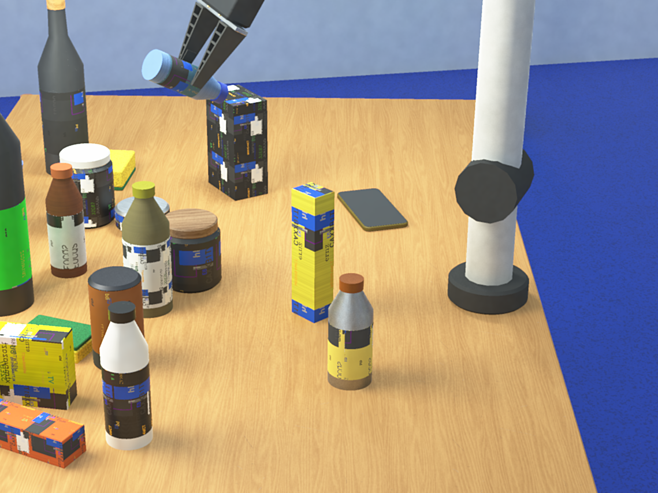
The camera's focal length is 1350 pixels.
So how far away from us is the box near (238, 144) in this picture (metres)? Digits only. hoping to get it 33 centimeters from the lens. 2.17
